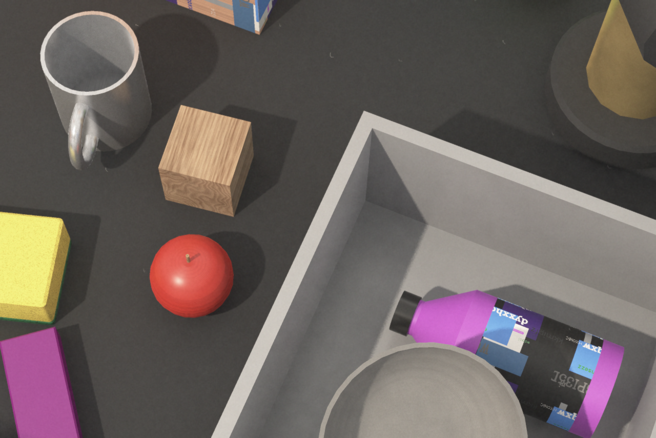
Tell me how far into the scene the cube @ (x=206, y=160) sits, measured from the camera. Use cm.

Around 96.1 cm.

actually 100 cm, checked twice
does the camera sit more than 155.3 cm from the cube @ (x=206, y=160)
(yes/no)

No

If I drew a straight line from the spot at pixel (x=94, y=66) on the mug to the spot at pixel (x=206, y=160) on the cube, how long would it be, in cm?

It comes to 15.1 cm.

